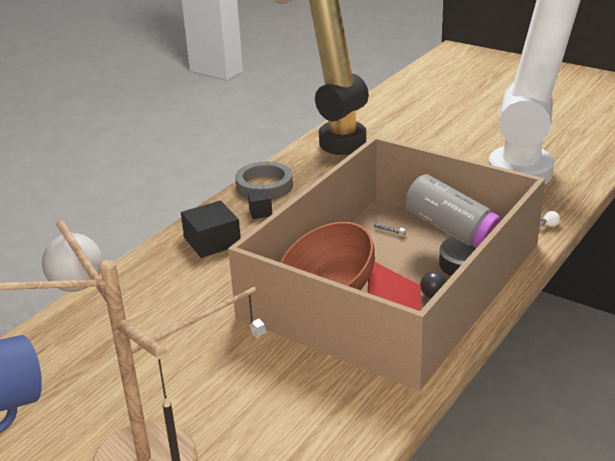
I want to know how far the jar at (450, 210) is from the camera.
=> 133.9 centimeters.
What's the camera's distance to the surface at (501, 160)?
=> 160.4 centimeters.
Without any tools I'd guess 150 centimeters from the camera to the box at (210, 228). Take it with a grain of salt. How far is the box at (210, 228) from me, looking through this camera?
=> 142.1 centimeters.
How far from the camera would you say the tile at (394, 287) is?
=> 126.8 centimeters.
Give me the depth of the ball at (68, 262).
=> 98.8 centimeters.
